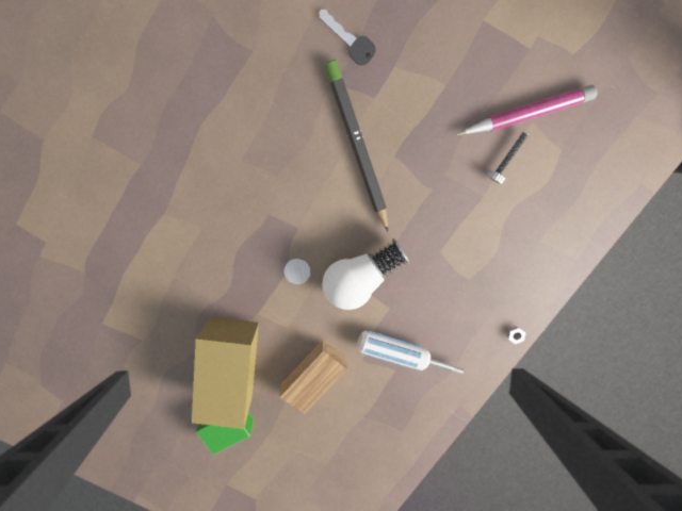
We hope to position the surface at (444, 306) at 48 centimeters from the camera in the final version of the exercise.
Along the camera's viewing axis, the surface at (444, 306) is 38.3 centimeters out.
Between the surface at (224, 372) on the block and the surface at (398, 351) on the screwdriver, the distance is 15.2 centimeters.
